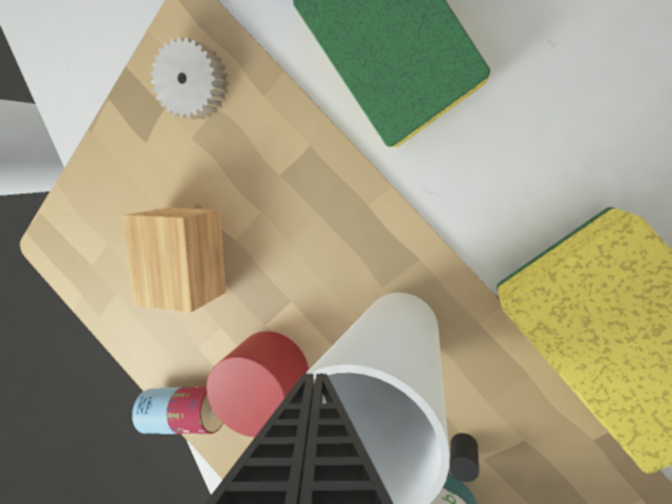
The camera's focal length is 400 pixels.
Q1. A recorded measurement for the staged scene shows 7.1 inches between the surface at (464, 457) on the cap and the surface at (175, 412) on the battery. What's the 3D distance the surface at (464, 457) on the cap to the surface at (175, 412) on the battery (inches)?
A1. 7.1 inches

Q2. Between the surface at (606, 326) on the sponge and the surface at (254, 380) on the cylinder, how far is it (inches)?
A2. 6.9 inches

